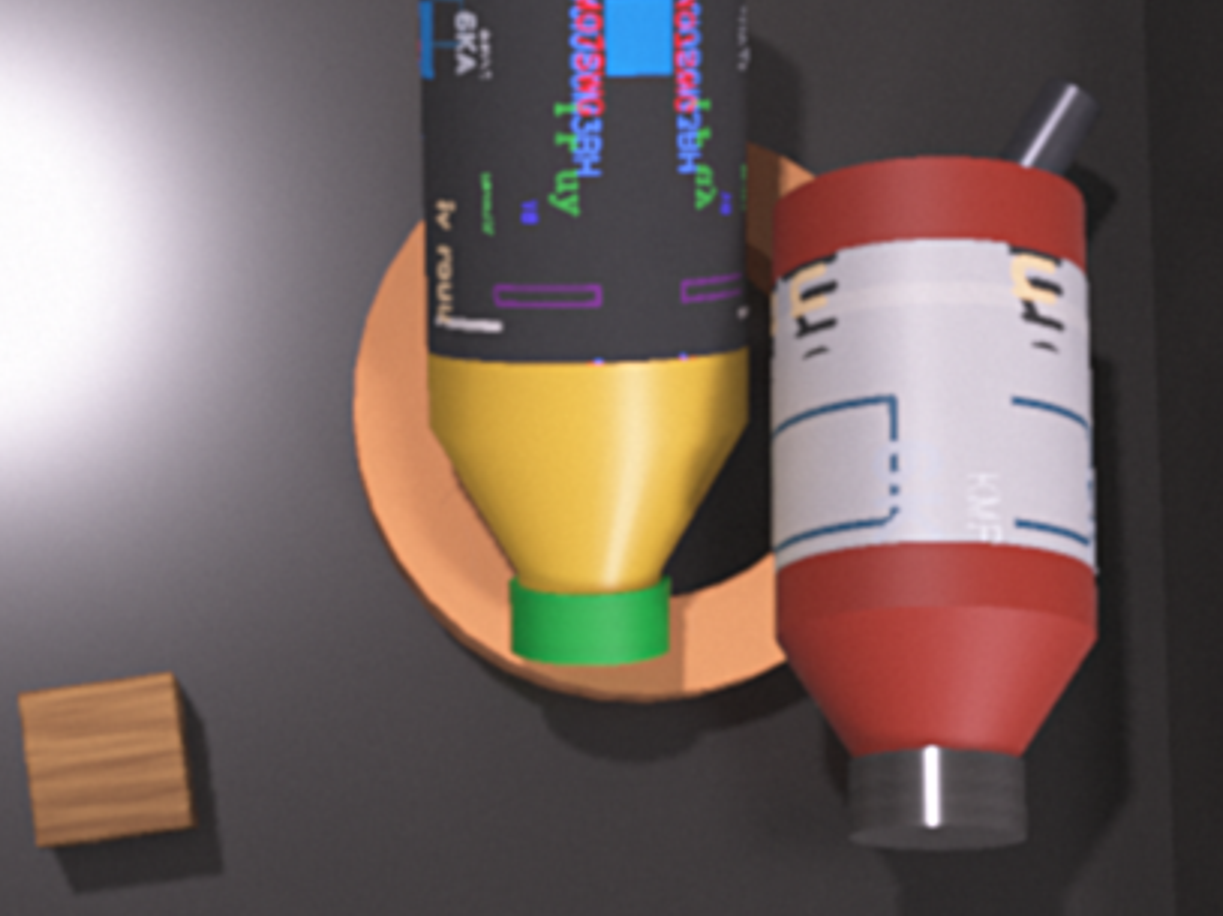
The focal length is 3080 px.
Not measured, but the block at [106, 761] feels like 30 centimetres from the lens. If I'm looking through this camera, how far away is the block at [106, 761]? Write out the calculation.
True span ≈ 3.1 cm
Opposite edges: (27, 771), (187, 750)
Span in pixels = √((187 - 27)² + (771 - 750)²) = 161 px
Depth = focal length · true span / span in pixels = 3080 · 3.1 / 161 = 59.3 cm
